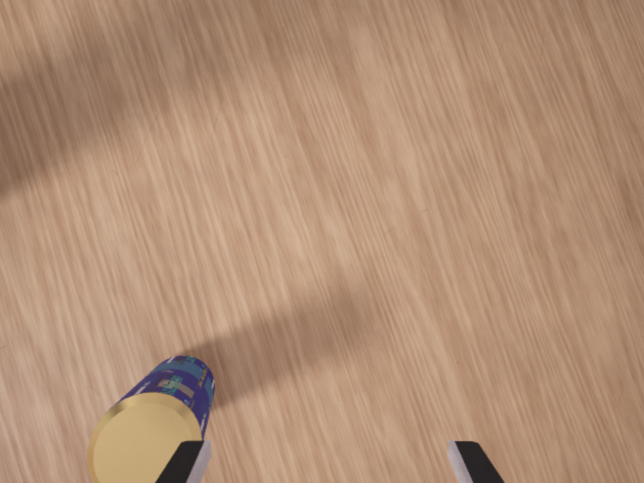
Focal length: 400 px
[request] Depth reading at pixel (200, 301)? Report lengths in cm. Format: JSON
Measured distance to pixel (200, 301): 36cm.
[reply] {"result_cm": 36}
